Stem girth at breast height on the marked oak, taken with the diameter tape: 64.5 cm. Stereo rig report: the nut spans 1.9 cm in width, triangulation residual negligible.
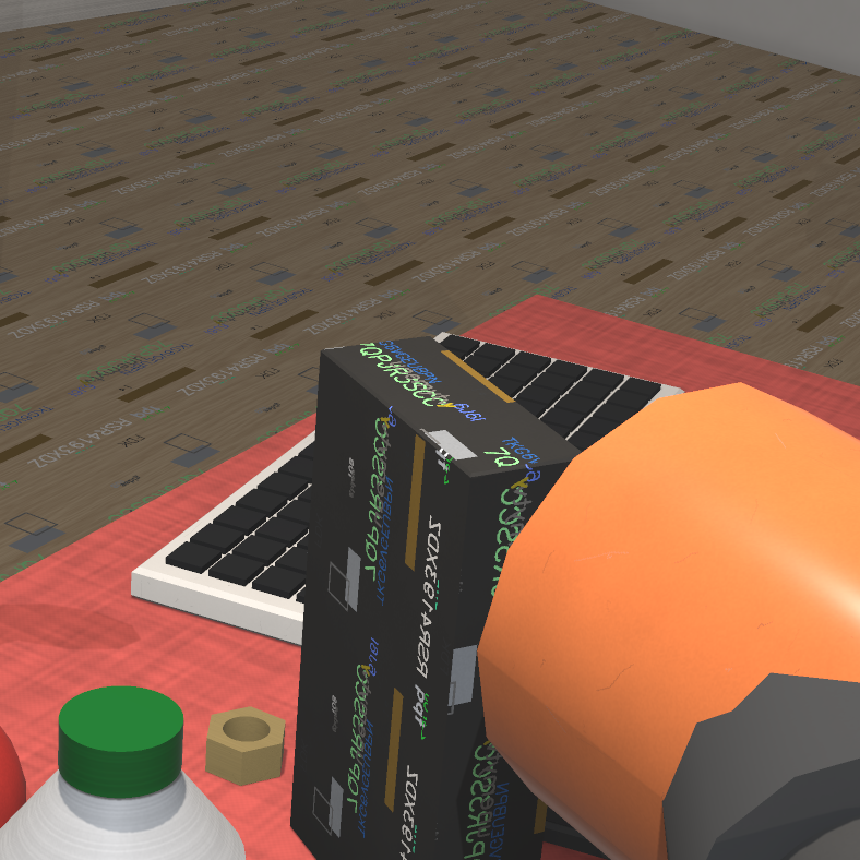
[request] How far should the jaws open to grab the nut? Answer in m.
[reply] 0.019m
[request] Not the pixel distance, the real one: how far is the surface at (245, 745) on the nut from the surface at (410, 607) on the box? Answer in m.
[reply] 0.104m
